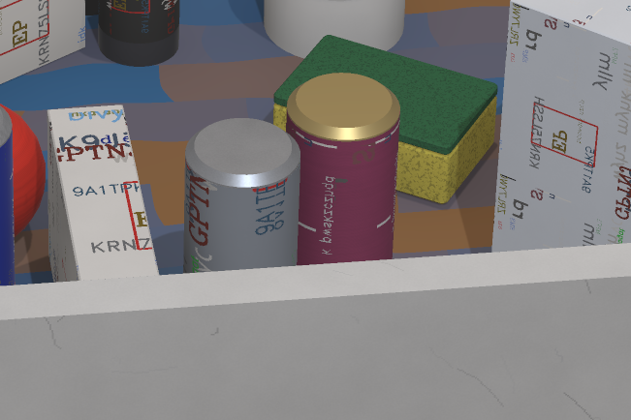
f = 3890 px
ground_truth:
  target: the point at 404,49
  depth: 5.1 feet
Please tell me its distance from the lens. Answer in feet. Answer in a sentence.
The camera sees the point at 404,49 at a depth of 5.1 feet.

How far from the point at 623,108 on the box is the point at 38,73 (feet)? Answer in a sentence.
Taking depth into account, the point at 623,108 on the box and the point at 38,73 are 1 foot apart.

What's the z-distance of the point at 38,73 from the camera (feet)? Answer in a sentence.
Measured from the camera, the point at 38,73 is 5 feet away.

